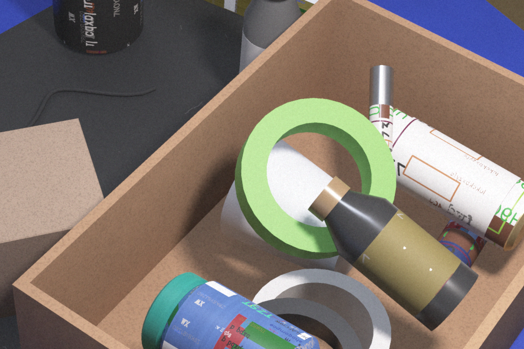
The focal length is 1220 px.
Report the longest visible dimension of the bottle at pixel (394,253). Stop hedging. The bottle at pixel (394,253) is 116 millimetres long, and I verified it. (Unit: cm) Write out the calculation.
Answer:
Actual size = 11.6 cm (from the question)
There's nothing to calculate: the length is 11.6 cm.
